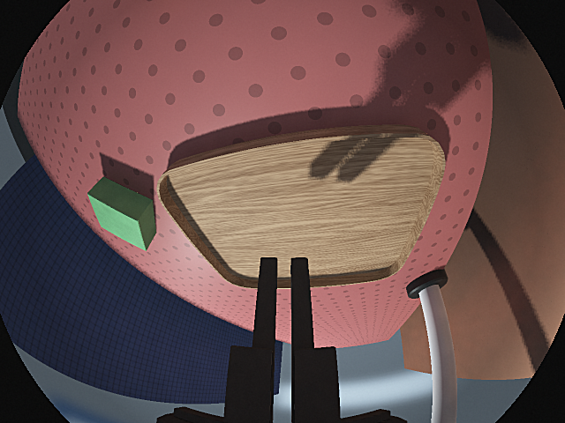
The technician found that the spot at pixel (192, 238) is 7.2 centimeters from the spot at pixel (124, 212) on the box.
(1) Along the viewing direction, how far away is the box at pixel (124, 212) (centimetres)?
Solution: 12.3
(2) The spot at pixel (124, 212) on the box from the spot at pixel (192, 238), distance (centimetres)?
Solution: 7.2
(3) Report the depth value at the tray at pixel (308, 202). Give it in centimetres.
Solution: 13.4
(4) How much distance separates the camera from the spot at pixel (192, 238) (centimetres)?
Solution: 16.5
